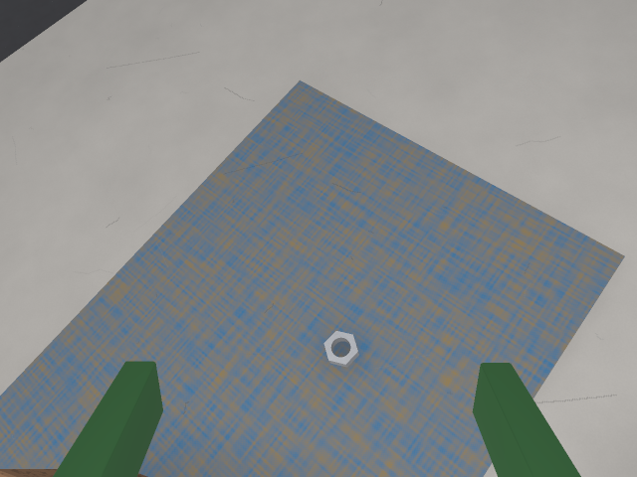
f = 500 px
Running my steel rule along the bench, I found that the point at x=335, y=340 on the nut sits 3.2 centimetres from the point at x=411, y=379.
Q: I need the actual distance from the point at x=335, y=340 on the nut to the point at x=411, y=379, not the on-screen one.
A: 3.2 centimetres
